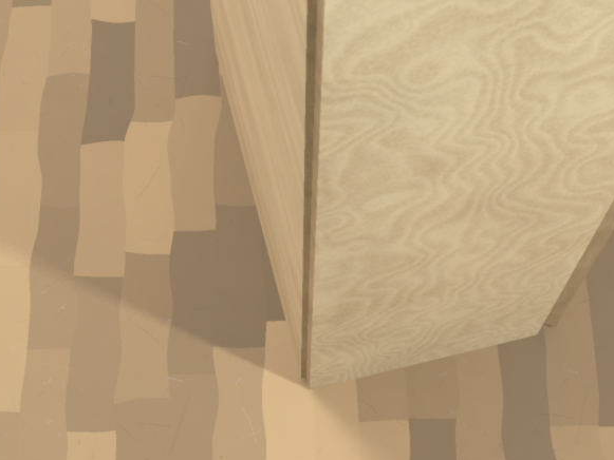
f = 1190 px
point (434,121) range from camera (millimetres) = 467
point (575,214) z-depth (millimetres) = 599
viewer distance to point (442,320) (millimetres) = 702
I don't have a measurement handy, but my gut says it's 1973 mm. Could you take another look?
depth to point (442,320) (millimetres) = 702
